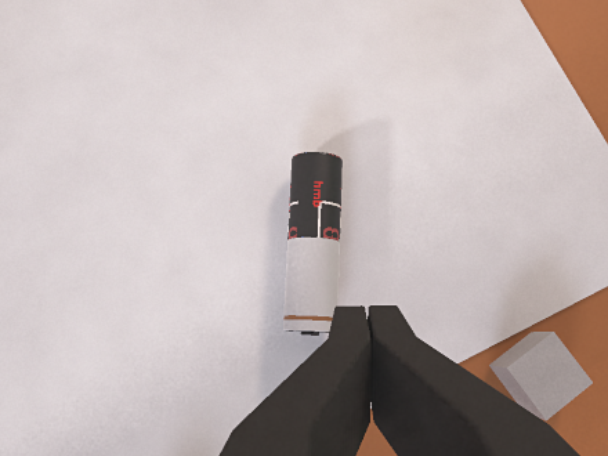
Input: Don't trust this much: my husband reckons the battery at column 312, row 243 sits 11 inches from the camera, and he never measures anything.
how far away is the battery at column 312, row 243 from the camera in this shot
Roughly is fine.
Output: Roughly 9 inches.
